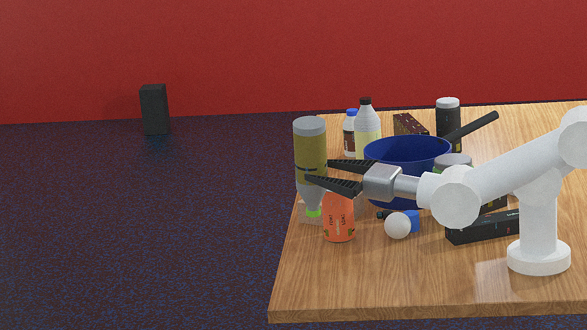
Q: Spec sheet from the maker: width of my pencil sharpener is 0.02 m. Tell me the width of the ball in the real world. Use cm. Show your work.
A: Distance from the camera ≈ 233.6 cm
Endpoints: (384, 225), (411, 225)
Size in pixels = 411 − 384 = 27 px
Focal length ≈ 1120 px
Actual size = distance from the camera × size in pixels ÷ focal length = 233.6 × 27 ÷ 1120 = 5.6 cm
